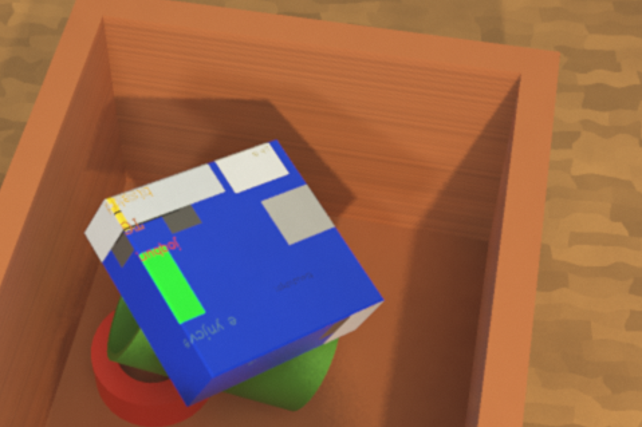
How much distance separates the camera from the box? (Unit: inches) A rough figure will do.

around 20 in

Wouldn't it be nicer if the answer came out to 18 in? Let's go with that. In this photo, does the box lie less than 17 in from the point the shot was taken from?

no

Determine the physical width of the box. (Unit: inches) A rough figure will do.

around 3 in

